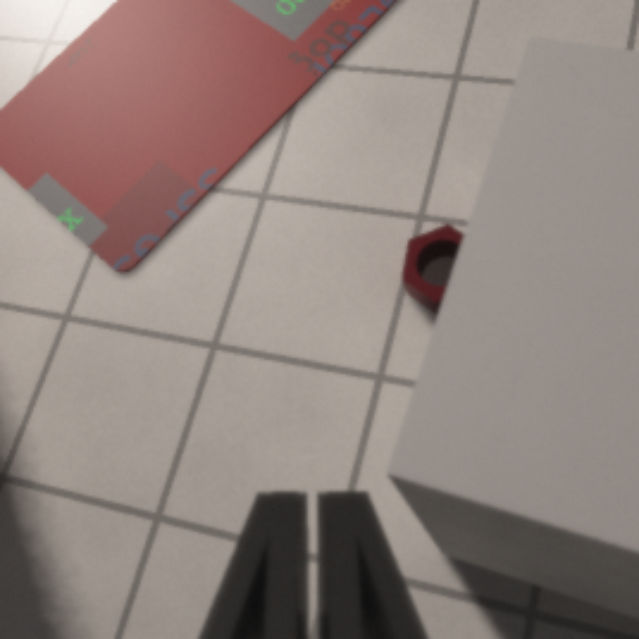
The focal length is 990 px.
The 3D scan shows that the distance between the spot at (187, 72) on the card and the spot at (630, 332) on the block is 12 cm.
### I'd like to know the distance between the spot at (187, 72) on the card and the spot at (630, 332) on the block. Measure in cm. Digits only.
12

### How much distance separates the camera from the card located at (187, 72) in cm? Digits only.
19.6

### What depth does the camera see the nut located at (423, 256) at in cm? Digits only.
16.5

